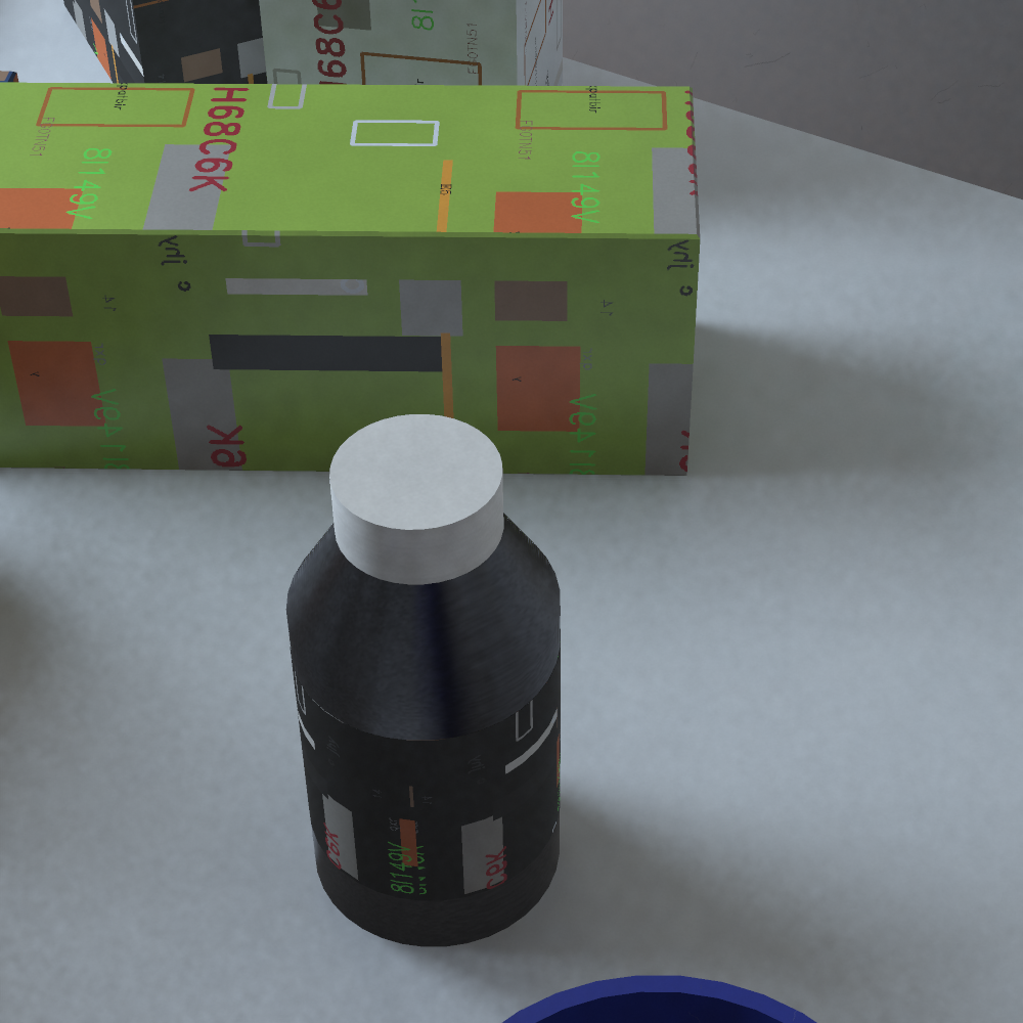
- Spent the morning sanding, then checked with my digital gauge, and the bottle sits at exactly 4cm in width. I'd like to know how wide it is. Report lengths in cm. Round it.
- 4cm.
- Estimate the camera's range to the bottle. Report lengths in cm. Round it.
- 32cm.
